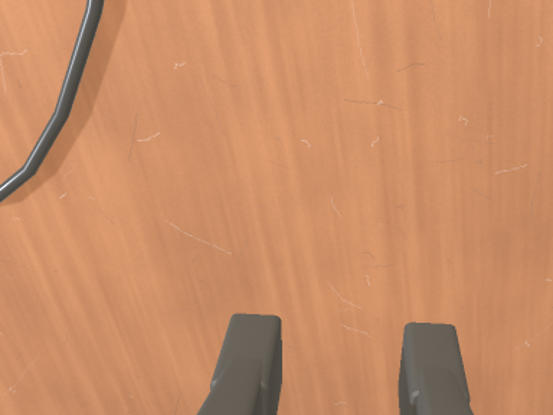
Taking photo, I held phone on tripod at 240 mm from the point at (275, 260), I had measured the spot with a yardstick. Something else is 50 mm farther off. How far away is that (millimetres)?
290 mm.
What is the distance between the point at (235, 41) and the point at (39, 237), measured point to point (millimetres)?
Approximately 109 mm.
